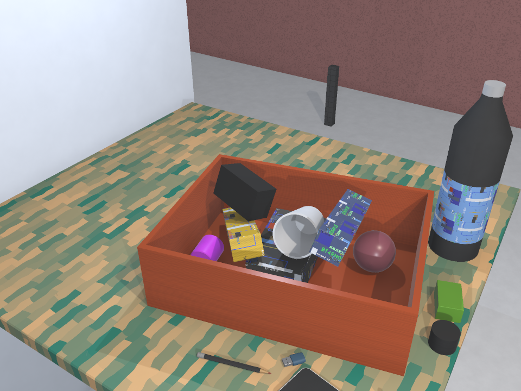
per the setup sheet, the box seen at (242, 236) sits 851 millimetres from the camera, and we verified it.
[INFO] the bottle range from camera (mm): 883
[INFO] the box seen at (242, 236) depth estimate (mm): 851
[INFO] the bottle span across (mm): 93
